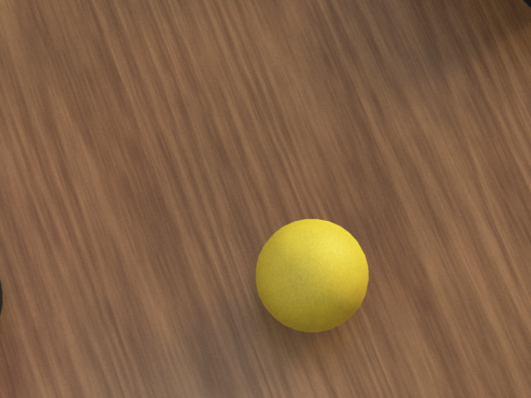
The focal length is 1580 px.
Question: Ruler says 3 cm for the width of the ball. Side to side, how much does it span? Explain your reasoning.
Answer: True span = 3.0 cm (as stated)
No estimate is needed, so the answer is 3.0 cm.
